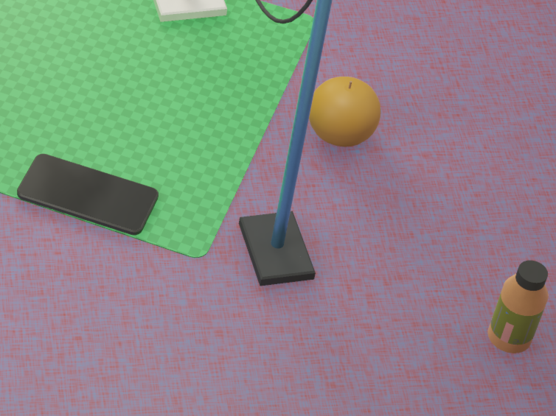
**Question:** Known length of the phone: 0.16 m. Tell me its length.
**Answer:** 0.16 m

